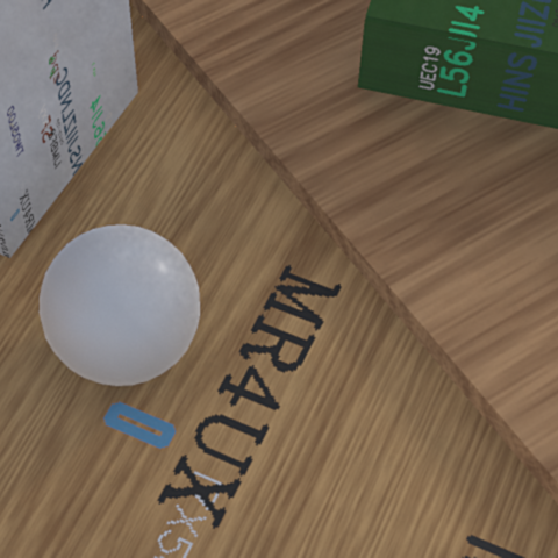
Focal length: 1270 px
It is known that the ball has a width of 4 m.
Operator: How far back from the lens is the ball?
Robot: 30 cm.
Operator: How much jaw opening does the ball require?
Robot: I think there's been a mix-up: it looks like 4 cm, not 4 m.
